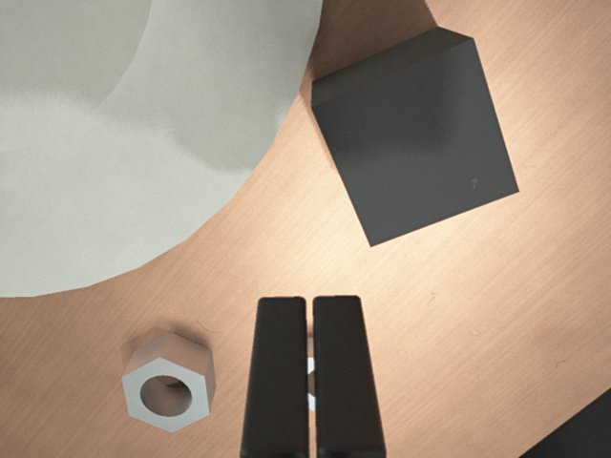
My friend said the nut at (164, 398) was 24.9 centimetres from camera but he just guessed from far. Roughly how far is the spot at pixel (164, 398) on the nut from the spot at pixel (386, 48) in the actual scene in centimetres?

about 16.1 centimetres

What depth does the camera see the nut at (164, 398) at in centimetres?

about 23 centimetres

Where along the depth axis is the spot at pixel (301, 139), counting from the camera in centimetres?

about 19.3 centimetres

